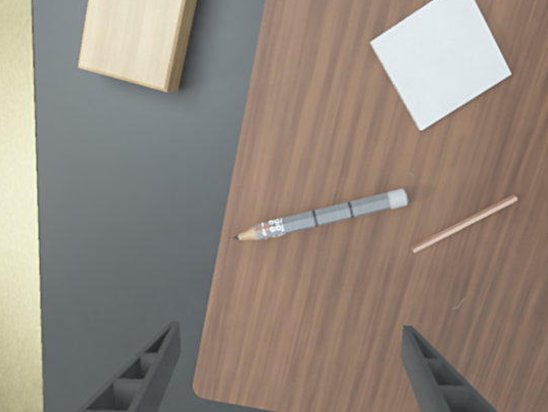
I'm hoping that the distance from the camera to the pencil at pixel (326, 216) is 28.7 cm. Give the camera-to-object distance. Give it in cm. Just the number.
25.5
